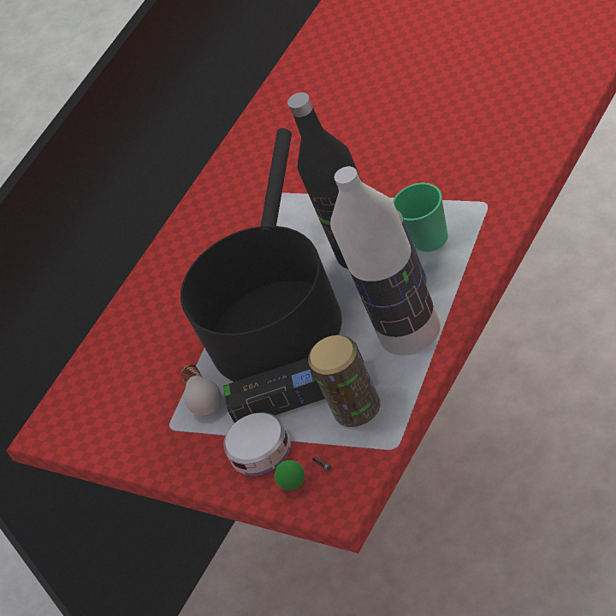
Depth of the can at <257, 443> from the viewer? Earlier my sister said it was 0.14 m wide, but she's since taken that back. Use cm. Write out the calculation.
Real size ≈ 8.2 cm
Edges: (229, 459), (284, 428)
Size in pixels = √((284 − 229)² + (459 − 428)²) = 63 px
Focal length ≈ 2020 px
Distance = focal length × real size / size in pixels = 2020 × 8.2 / 63 = 262.9 cm
